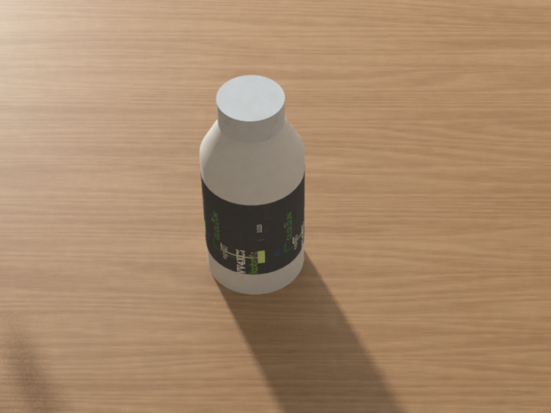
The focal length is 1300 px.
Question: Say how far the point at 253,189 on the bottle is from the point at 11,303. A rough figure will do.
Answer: approximately 14 centimetres

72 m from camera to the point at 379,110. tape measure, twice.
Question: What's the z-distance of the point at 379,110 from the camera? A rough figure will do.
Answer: I think there's been a mix-up: it looks like 72 centimetres, not 72 m.

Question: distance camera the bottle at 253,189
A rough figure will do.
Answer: approximately 57 centimetres

